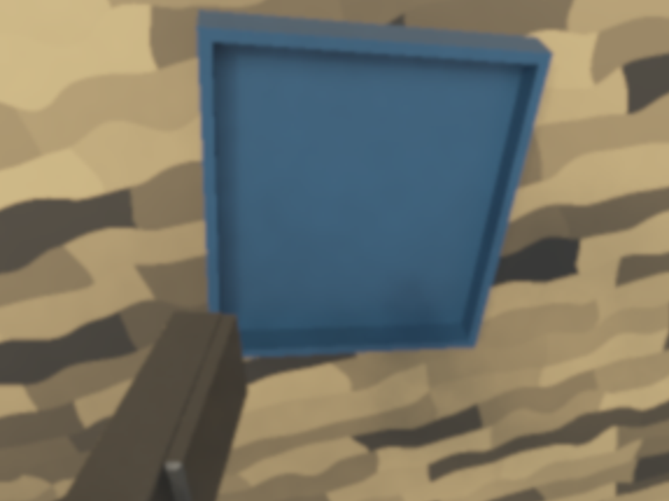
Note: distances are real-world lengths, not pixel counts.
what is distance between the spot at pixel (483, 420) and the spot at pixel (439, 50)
They're about 163 millimeters apart.
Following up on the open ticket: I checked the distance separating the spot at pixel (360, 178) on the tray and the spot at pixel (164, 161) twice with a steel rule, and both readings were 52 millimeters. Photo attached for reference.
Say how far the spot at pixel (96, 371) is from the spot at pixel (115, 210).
It comes to 62 millimeters.
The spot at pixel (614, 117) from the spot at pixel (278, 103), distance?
I get 97 millimeters.
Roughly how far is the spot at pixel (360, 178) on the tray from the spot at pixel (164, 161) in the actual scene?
Straight line: 52 millimeters.
